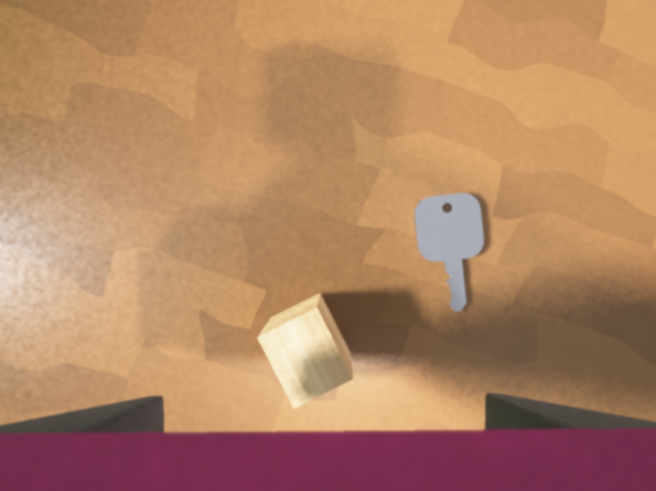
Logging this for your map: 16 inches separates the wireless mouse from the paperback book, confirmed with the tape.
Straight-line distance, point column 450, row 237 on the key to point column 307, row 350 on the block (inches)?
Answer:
3 inches
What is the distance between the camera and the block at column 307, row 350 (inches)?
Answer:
6.7 inches
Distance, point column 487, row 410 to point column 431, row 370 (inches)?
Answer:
2.8 inches
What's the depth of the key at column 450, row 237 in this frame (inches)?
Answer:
7.8 inches
